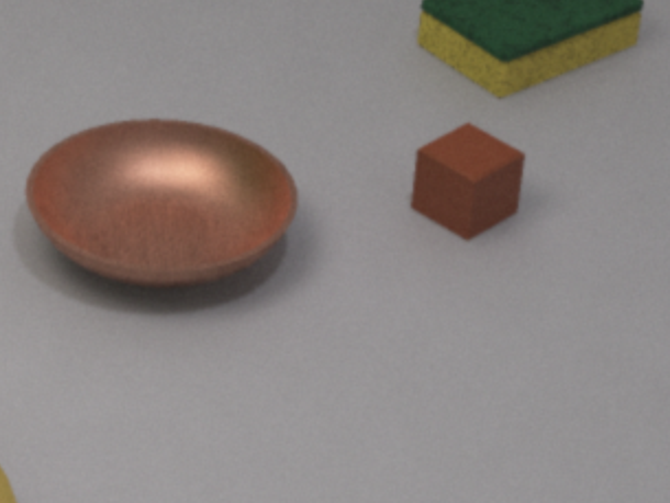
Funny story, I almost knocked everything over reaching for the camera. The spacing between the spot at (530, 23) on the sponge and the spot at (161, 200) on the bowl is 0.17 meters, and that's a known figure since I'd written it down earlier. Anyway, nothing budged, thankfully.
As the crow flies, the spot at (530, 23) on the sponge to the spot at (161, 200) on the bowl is 0.17 meters.
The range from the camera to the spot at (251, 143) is 0.889 meters.
